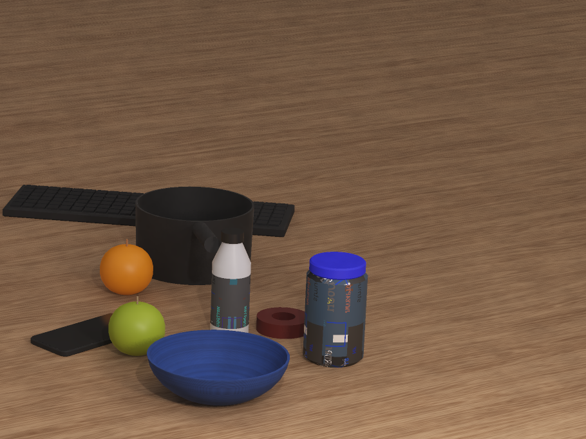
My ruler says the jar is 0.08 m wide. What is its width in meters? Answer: 0.08
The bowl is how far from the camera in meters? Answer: 2.98
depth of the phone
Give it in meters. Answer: 3.08
